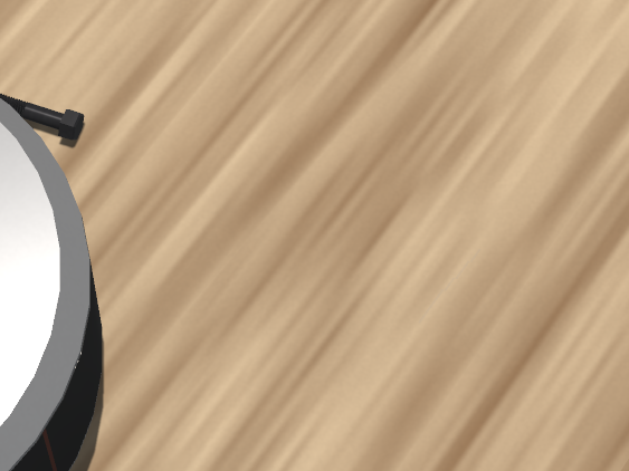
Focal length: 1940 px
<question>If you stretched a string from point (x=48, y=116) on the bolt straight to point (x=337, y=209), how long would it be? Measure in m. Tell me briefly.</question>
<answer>Estimated: 0.051 meters.</answer>
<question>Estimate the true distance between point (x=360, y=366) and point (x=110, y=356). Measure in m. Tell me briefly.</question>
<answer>0.04 meters</answer>
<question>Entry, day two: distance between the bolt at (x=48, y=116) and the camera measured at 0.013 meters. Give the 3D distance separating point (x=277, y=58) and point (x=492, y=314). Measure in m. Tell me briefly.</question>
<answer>That's roughly 0.06 meters.</answer>
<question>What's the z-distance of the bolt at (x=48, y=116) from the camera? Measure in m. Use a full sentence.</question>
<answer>I think there's been a mix-up: it looks like 0.328 meters, not 0.013 meters.</answer>
